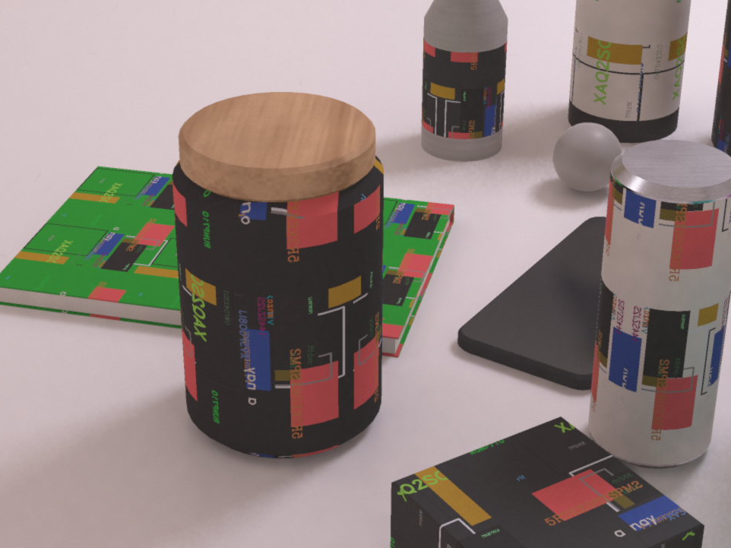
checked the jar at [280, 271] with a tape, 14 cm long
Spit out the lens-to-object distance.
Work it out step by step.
Actual span = 14.0 cm (from the question)
Endpoints: (277, 92), (277, 457)
Span in pixels = 457 - 92 = 365 px
Focal length ≈ 1530 px
Distance from the camera = focal length * actual span / span in pixels = 1530 * 14.0 / 365 = 58.7 cm
